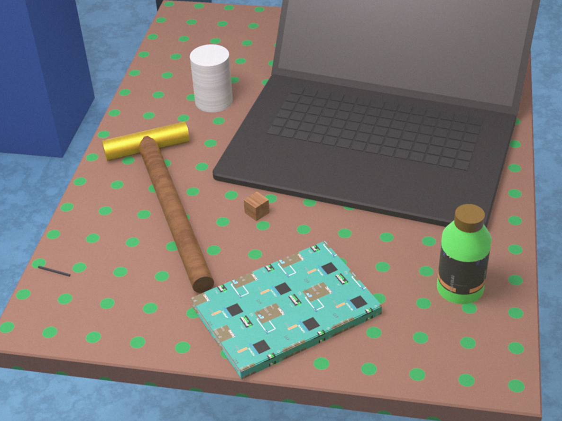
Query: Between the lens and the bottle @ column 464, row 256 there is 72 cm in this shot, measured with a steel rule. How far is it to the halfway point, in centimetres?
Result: 36 centimetres
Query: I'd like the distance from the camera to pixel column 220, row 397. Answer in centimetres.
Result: 130.2 centimetres
